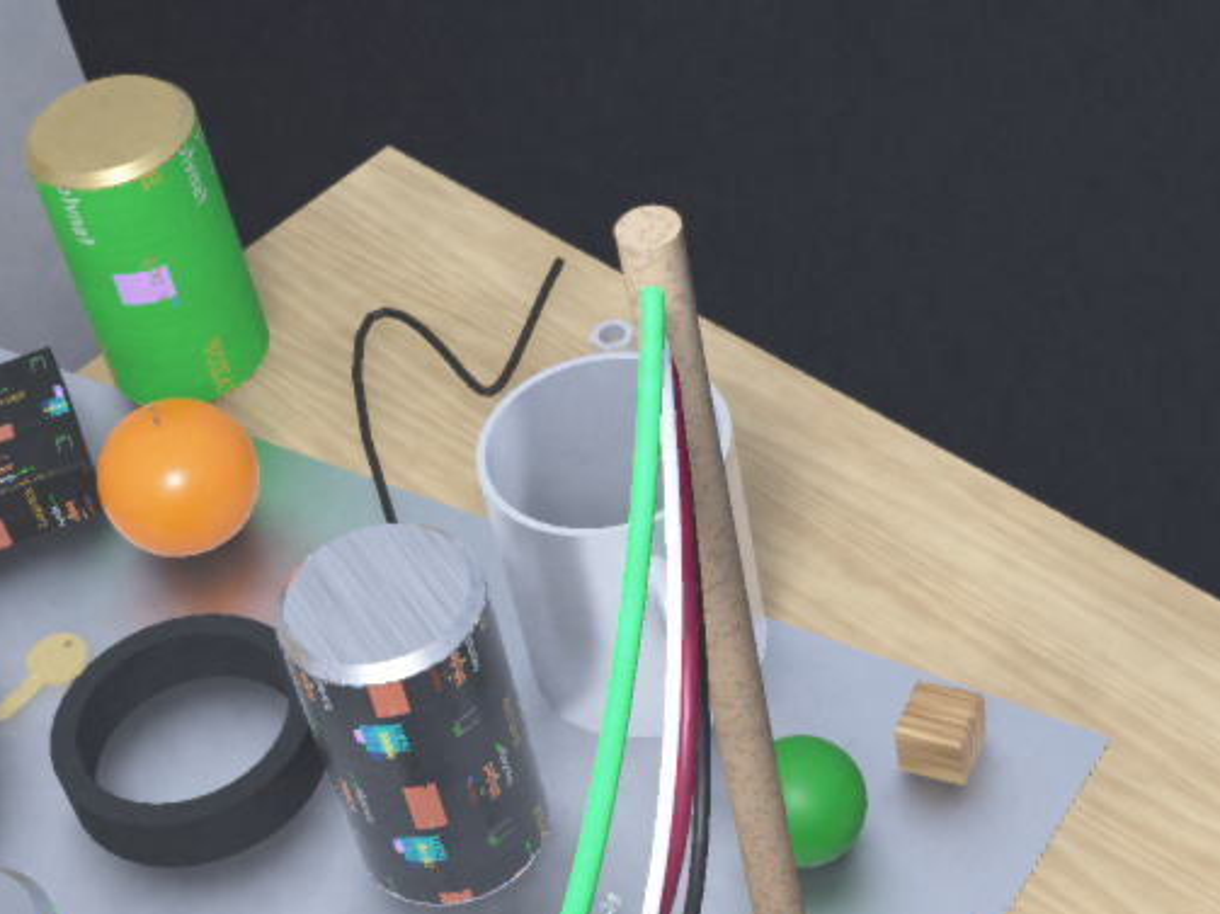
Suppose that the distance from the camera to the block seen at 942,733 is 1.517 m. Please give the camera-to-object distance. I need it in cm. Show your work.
Distance from the camera = 151.7 cm (given)
There's nothing to calculate: the depth is 151.7 cm.
